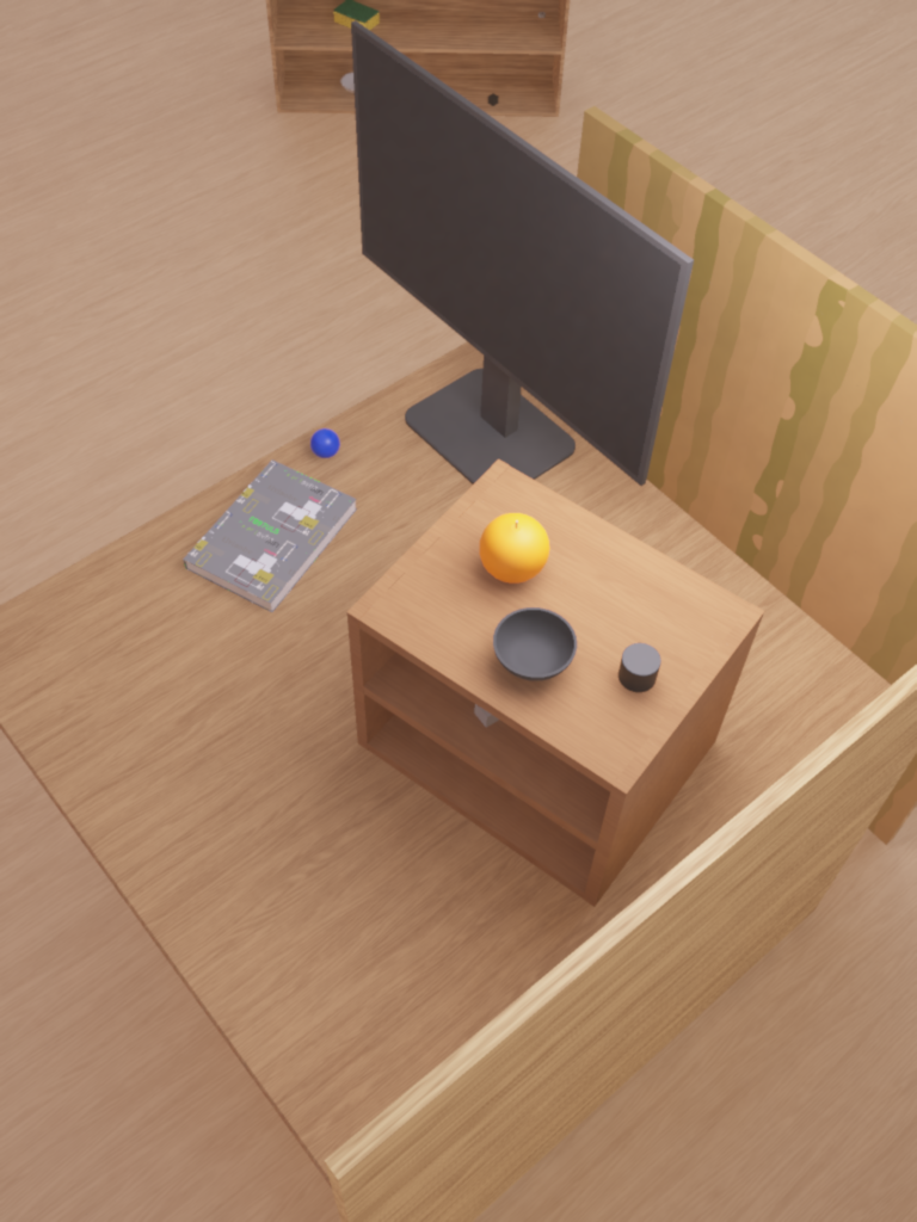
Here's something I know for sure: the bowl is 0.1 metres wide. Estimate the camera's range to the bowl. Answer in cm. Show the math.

True span = 10.0 cm (given)
Opposite edges: (493, 644), (576, 644)
Apparent span = 576 - 493 = 83 px
Focal length: about 1280 px
Distance from the camera = focal length * true span / apparent span = 1280 * 10.0 / 83 = 154.2 cm
